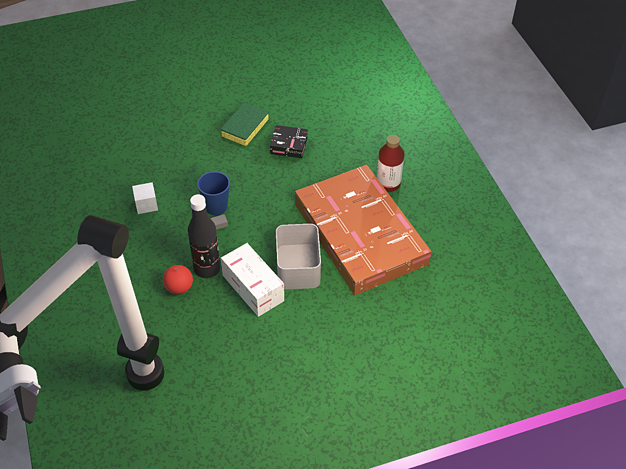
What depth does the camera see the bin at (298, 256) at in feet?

6.7 feet

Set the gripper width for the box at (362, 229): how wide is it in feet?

0.7 feet

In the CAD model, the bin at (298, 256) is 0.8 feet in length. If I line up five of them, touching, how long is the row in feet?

4 feet

